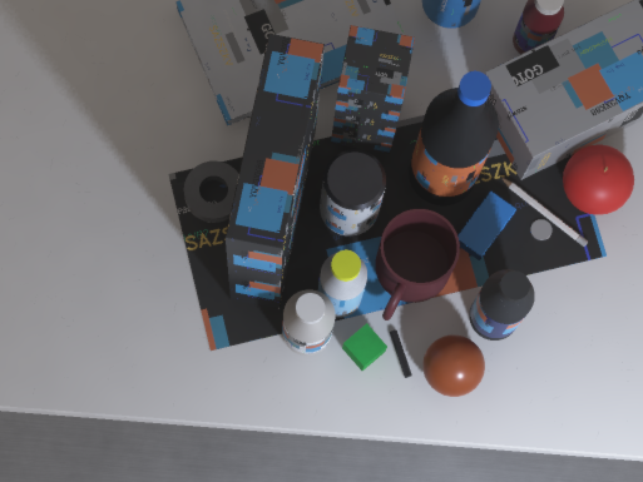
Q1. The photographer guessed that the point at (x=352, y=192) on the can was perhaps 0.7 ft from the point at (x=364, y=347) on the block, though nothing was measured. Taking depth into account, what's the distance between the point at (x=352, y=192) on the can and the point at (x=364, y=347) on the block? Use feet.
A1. 0.6 ft.

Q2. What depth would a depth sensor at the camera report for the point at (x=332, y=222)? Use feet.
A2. 6 ft.

